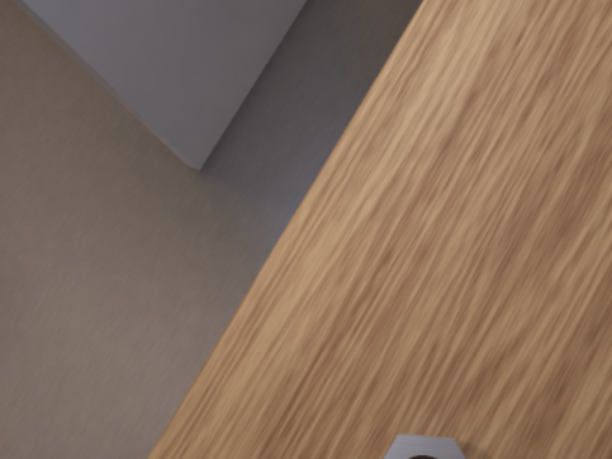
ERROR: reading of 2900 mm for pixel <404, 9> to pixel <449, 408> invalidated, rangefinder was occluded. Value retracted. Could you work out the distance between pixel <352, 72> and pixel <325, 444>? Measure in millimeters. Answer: 1312
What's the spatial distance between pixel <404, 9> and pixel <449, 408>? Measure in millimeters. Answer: 1423
